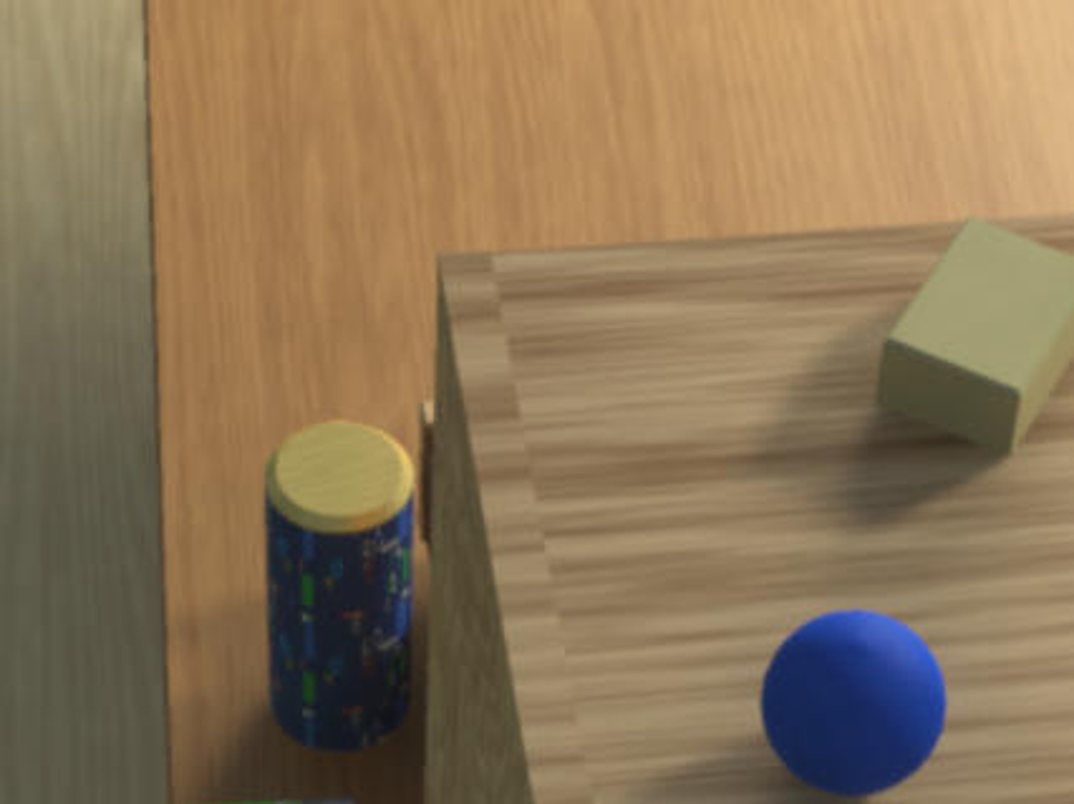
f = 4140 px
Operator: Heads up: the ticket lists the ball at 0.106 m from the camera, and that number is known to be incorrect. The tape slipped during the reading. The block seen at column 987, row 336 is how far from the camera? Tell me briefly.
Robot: Somewhere near 1.182 m.
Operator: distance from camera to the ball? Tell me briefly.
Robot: 1.068 m, roughly.
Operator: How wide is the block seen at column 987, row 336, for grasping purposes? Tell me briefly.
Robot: Roughly 0.047 m.
